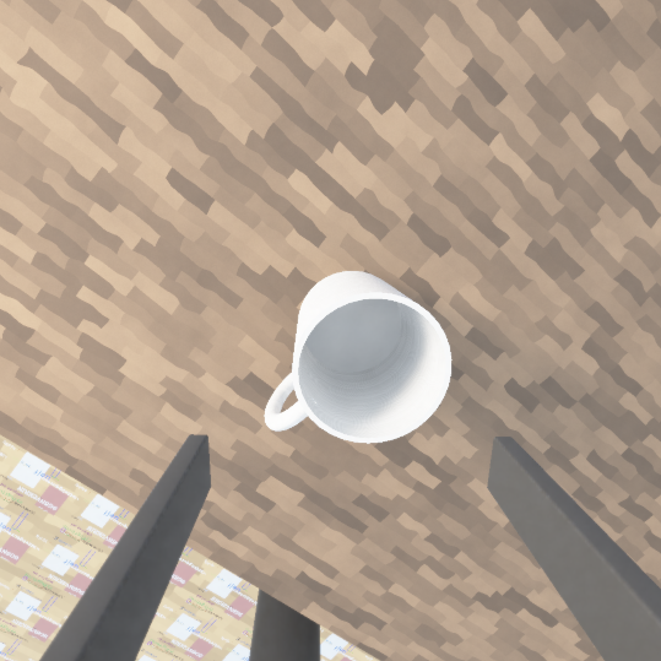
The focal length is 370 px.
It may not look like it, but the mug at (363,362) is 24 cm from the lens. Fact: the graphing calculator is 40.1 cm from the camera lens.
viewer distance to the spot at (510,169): 21.7 cm
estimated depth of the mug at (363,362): 24 cm
